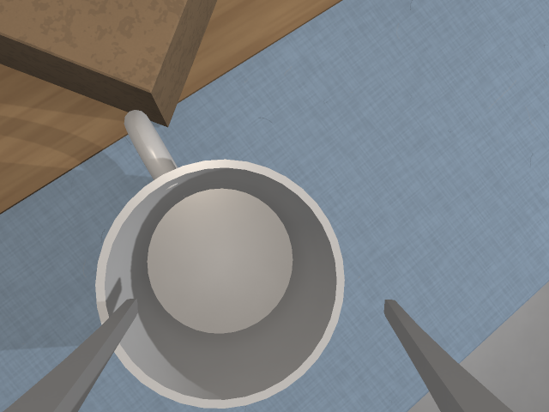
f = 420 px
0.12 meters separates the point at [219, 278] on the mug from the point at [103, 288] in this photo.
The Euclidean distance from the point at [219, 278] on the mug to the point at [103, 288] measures 0.12 meters.
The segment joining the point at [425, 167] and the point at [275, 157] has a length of 0.114 meters.
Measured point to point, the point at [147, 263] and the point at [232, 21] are 0.179 meters apart.
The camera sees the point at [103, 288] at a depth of 0.175 meters.
